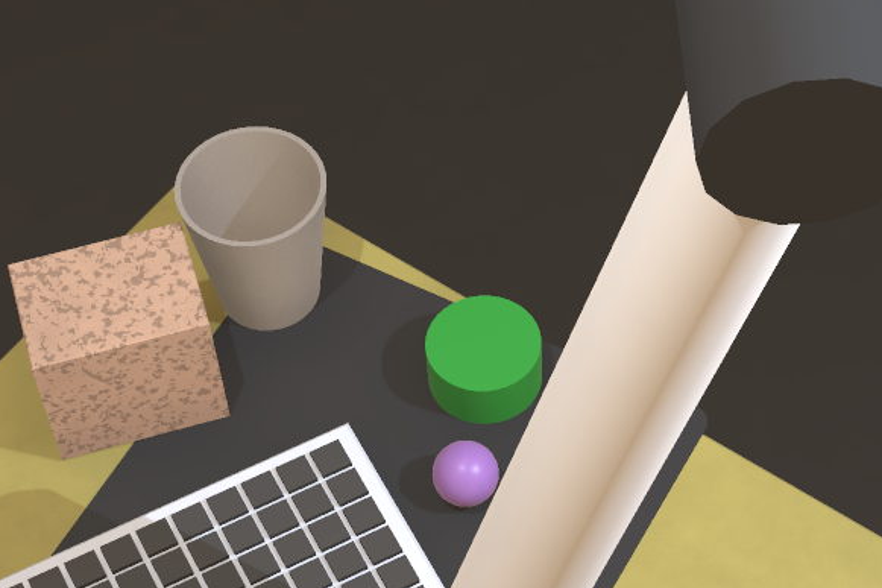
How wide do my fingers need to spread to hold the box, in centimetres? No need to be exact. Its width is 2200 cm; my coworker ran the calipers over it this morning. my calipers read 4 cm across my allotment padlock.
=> Roughly 9 cm. The 2200 cm figure must have the wrong number or unit.
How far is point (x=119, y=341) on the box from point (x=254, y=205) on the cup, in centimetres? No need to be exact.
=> about 14 cm
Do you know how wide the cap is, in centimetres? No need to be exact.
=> about 6 cm
